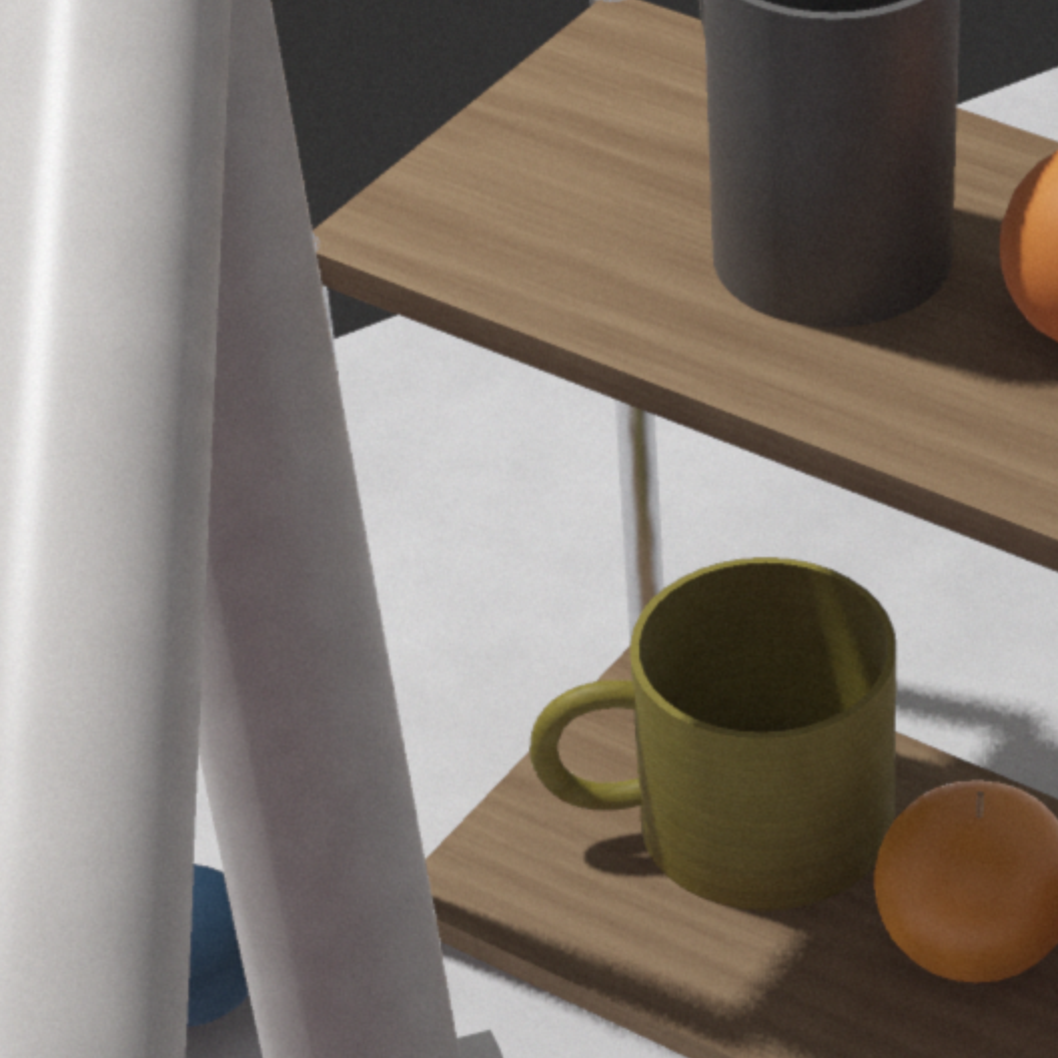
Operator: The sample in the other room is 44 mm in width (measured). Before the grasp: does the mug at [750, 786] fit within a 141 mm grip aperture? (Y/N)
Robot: Y
